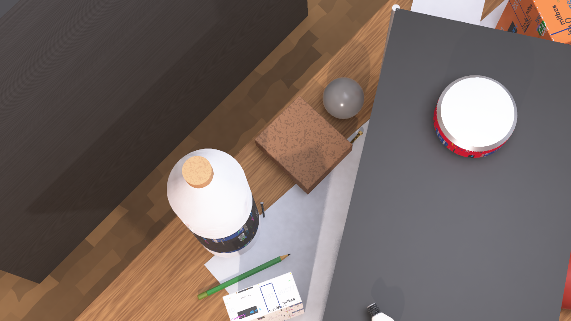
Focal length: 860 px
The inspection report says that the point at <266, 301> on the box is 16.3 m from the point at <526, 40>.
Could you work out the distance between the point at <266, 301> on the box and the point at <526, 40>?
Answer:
That 16.3 m doesn't fit this picture. I'd estimate 16.3 inches.
